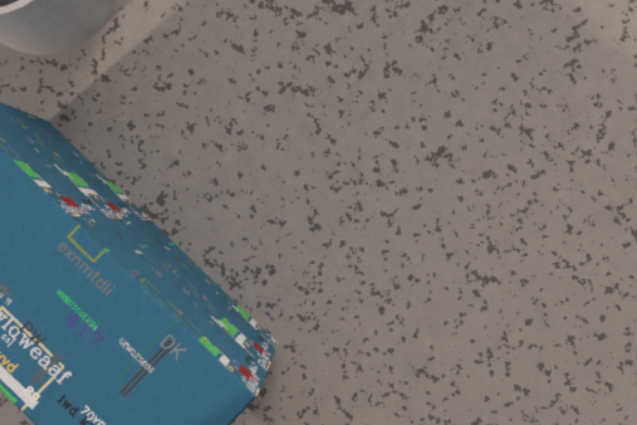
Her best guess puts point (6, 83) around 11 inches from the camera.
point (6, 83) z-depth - 24.3 inches.
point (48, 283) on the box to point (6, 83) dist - 9 inches.
